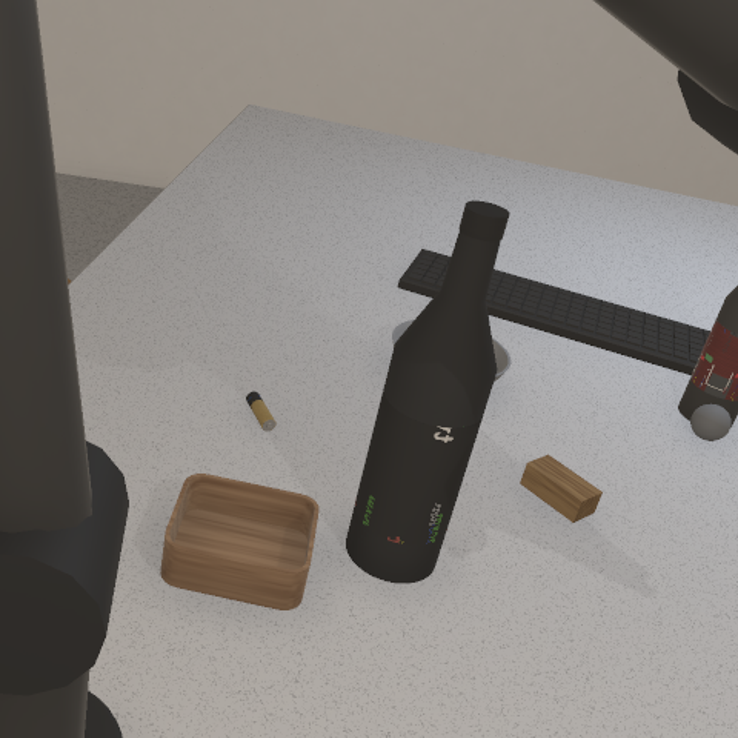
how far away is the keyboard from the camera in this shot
About 121 cm.
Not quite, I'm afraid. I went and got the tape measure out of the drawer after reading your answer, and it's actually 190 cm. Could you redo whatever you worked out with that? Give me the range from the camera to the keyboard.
190 cm.
